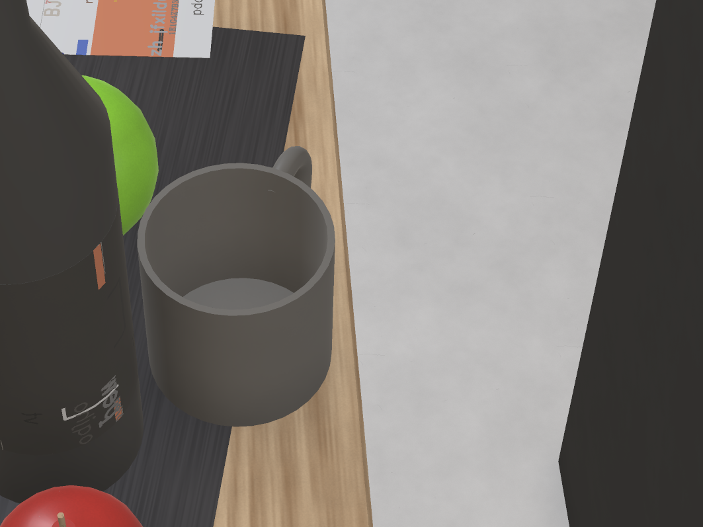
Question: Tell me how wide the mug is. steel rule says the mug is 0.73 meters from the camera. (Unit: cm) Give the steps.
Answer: Depth ≈ 73.0 cm (your figure)
Edge pixels: (143, 299), (333, 279)
Span in the image = √((333 - 143)² + (299 - 279)²) = 191 px
Focal length ≈ 1800 px
Real span = depth · span in the image / focal length = 73.0 · 191 / 1800 = 7.7 cm
